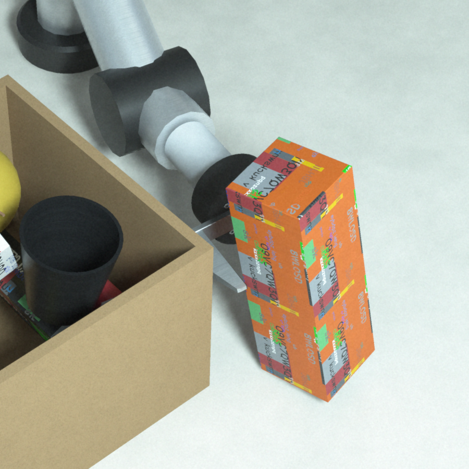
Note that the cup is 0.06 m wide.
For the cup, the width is 0.06 m.
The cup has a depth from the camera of 1.06 m.
